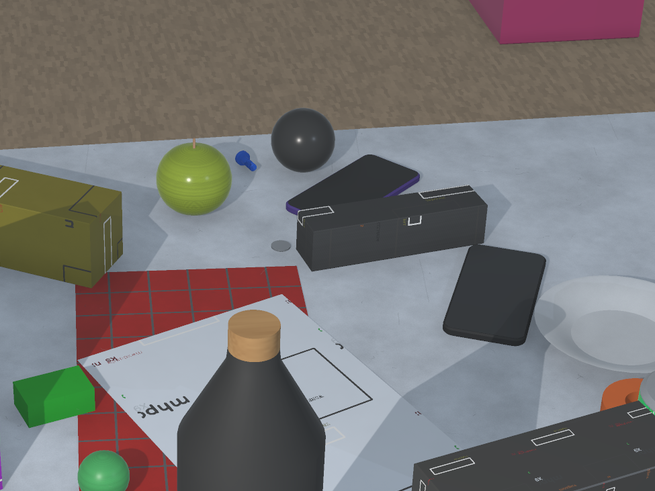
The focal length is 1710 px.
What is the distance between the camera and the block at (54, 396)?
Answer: approximately 1.39 meters
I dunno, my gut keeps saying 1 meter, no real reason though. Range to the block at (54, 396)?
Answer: approximately 1.39 meters
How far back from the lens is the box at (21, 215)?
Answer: approximately 1.56 meters
